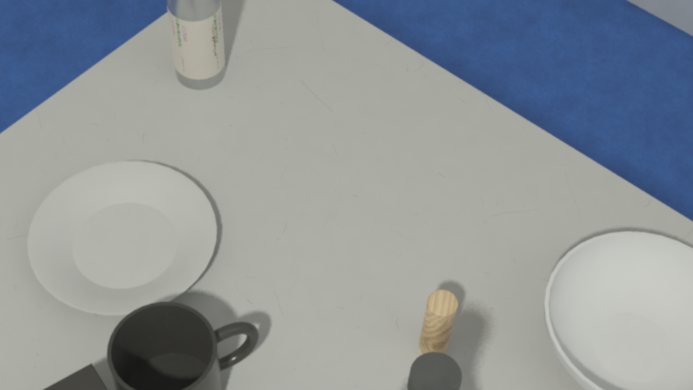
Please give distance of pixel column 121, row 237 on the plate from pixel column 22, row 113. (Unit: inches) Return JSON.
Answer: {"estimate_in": 47.1}
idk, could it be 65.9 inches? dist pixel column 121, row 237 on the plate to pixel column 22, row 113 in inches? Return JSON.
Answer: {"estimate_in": 47.1}
